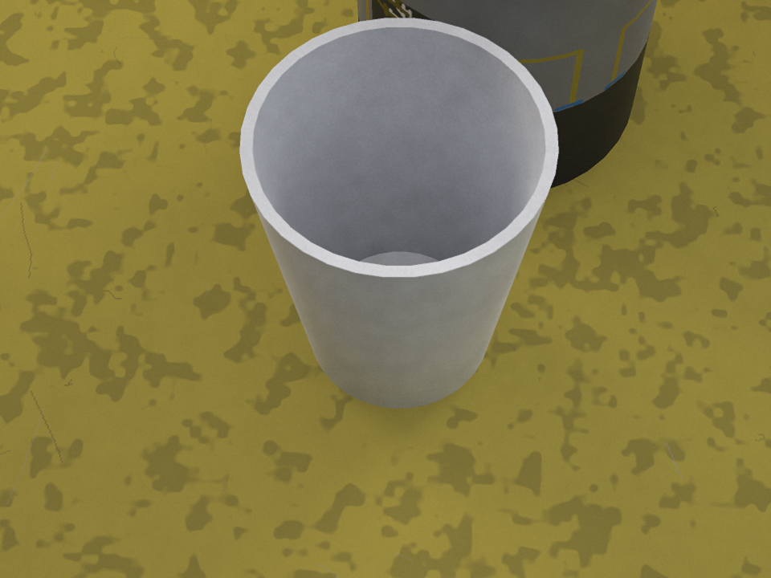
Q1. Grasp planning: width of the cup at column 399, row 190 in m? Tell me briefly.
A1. 0.072 m, roughly.

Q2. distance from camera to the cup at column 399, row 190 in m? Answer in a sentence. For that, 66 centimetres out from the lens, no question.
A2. You said it's 0.66 m.

